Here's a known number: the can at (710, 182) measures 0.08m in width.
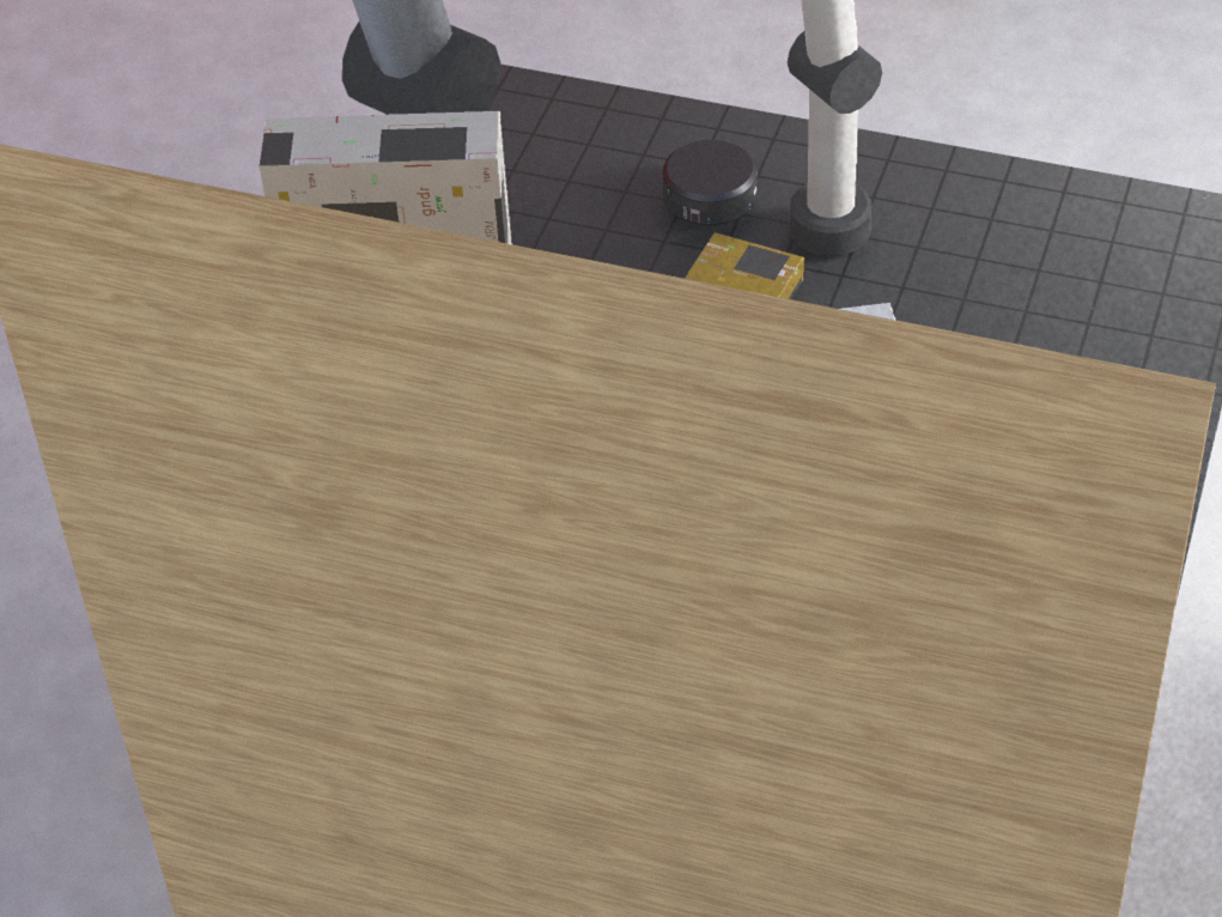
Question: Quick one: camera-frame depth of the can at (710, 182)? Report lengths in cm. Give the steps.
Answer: Real size = 8.0 cm (from the question)
Edges: (663, 182), (757, 182)
Apparent size = 757 - 663 = 94 px
Focal length ≈ 2560 px
Depth = focal length × real size / apparent size = 2560 × 8.0 / 94 = 217.9 cm
